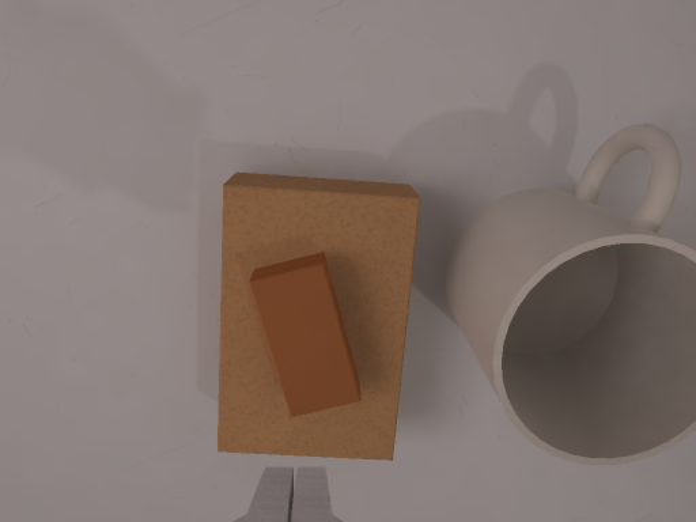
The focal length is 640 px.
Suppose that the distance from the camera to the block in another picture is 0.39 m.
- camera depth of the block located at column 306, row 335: 0.259 m
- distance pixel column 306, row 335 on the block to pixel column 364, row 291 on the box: 0.034 m
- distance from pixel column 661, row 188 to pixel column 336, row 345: 0.135 m
